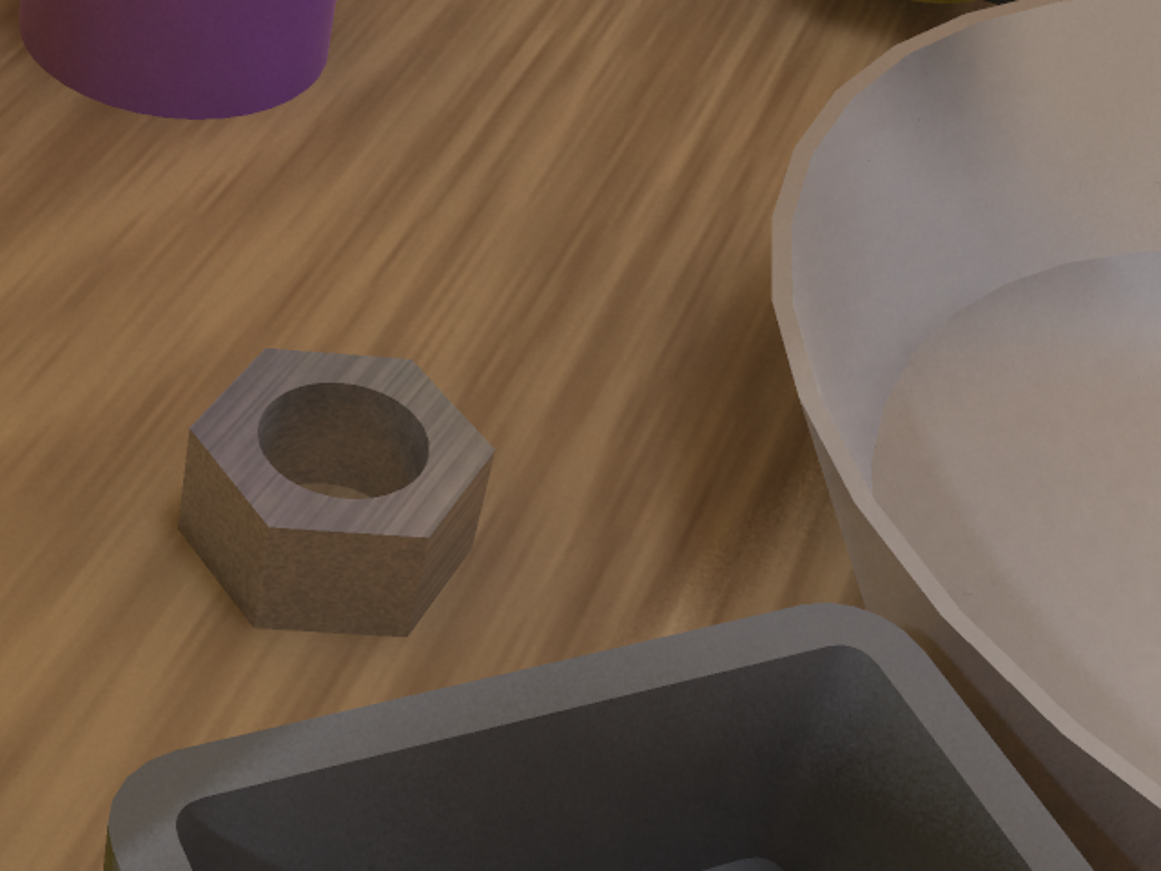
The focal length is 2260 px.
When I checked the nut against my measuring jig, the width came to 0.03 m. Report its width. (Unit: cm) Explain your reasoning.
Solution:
Real size ≈ 3.0 cm (your figure)
There's nothing to calculate: the width is 3.0 cm.
